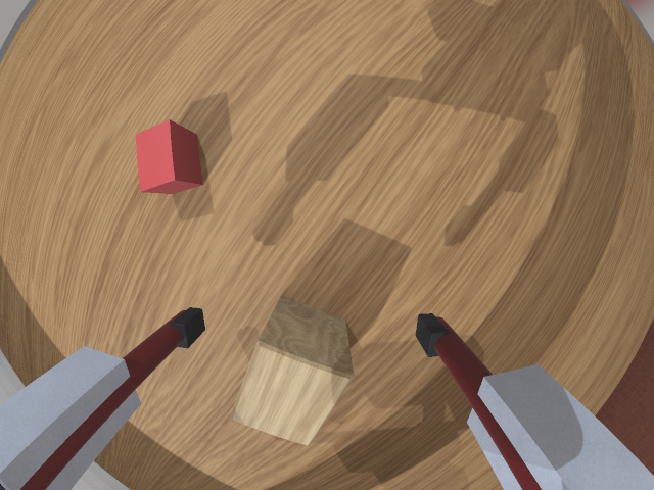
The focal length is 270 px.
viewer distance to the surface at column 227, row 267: 6.5 in
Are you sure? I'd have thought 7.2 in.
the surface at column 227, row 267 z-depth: 6.5 in
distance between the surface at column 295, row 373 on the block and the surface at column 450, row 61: 8.5 in
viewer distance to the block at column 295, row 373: 4.1 in
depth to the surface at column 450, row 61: 5.7 in
